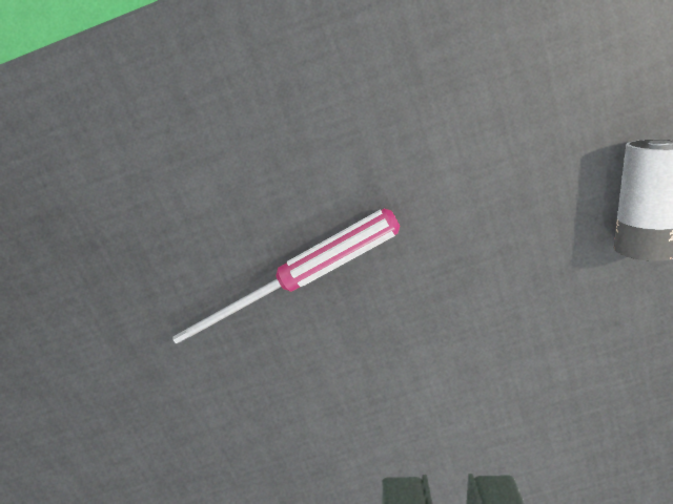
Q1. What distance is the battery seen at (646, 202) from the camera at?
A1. ~295 mm

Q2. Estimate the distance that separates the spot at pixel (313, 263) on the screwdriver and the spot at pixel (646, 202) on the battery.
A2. ~181 mm

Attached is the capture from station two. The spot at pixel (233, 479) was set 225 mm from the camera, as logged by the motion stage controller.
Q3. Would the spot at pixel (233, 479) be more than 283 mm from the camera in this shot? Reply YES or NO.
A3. NO

